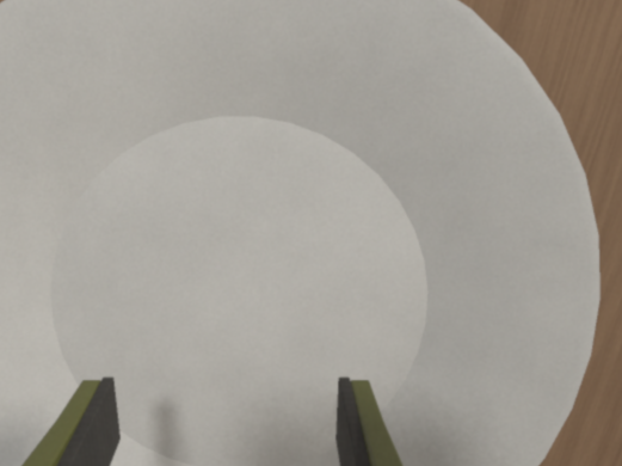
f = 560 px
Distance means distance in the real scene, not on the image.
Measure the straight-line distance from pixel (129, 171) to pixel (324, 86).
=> Roughly 5.9 cm in a straight line.
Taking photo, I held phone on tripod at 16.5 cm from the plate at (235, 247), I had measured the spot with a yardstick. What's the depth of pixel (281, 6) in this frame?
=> That's 14.1 cm.
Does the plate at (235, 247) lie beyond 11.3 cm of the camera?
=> Yes.
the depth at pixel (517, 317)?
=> That's 16.8 cm.
